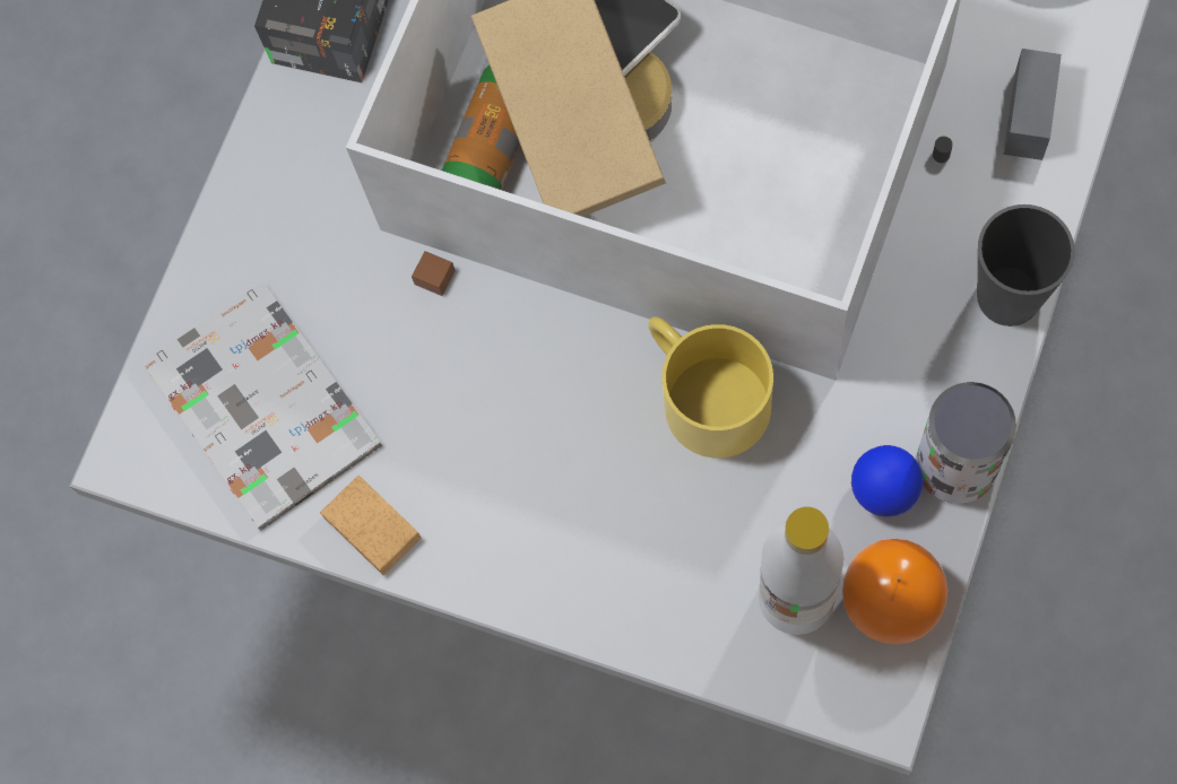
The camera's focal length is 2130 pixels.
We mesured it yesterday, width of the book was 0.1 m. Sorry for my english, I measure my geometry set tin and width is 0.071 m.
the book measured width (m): 0.1
